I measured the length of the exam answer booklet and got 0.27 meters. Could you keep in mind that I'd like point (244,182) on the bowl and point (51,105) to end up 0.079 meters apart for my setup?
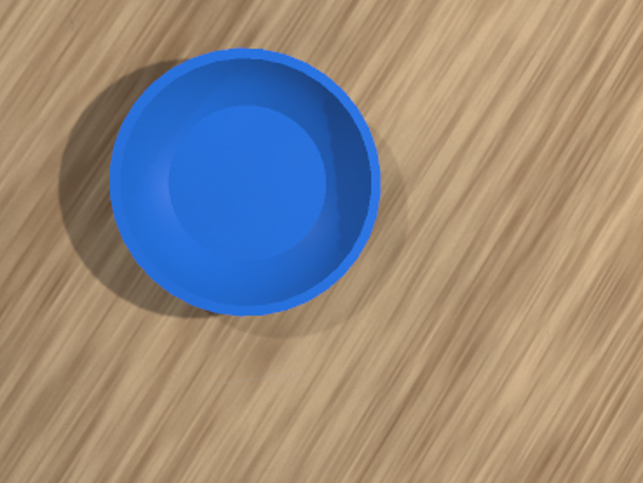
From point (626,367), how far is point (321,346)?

Roughly 0.11 meters.

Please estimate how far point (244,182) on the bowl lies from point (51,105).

Roughly 0.061 meters.

